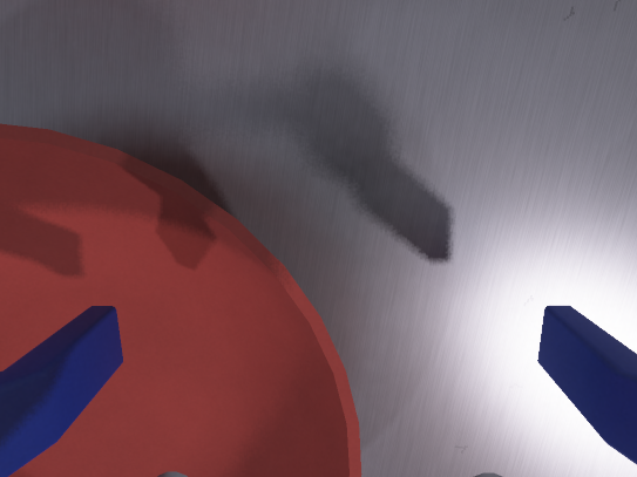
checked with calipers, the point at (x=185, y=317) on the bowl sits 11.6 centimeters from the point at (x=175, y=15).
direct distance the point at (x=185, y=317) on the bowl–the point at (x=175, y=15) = 11.6 centimeters.
